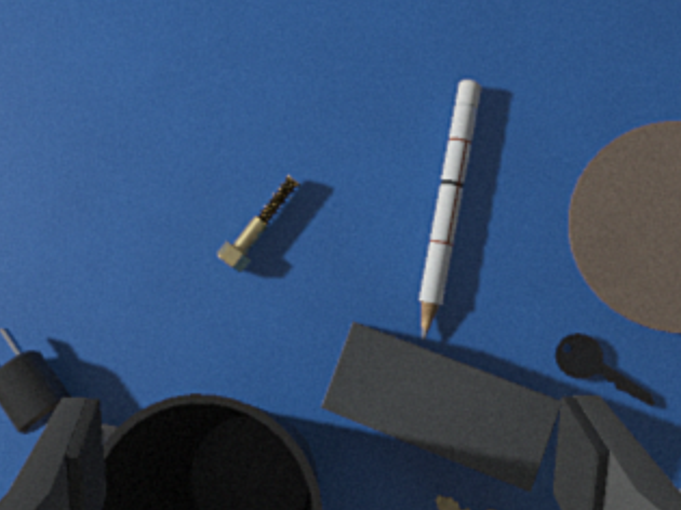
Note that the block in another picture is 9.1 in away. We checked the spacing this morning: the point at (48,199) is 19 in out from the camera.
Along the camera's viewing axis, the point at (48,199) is 19 in out.
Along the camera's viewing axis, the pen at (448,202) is 18 in out.
